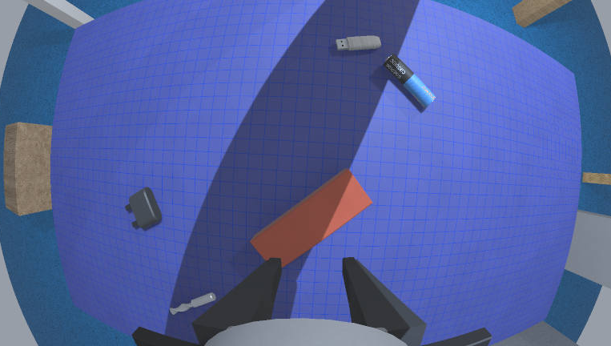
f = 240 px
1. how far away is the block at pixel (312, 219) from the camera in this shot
21.3 cm
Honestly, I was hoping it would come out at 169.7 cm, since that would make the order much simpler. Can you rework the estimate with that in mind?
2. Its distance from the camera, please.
21.3 cm
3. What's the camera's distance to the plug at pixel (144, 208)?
22.4 cm
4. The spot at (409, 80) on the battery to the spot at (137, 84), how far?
32.5 cm
